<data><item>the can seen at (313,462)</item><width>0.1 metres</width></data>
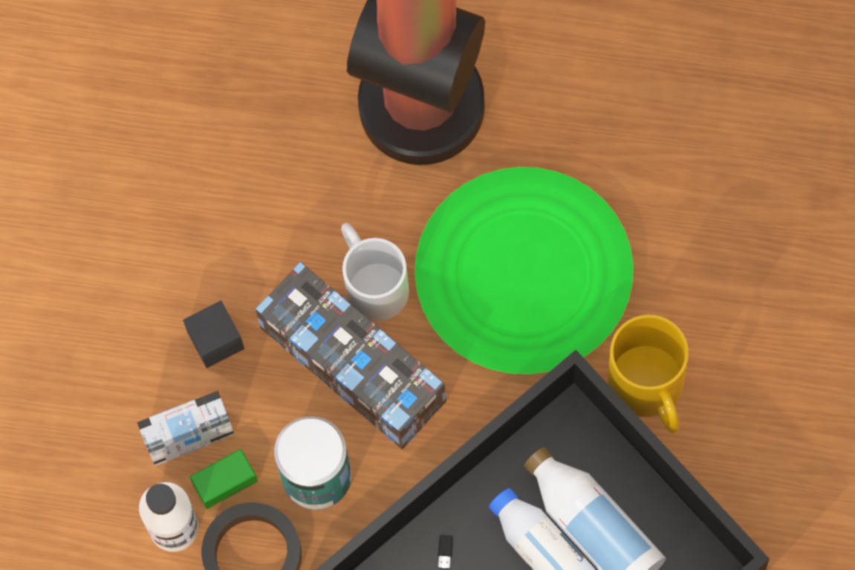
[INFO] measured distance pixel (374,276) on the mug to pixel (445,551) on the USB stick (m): 0.43
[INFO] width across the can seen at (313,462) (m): 0.1
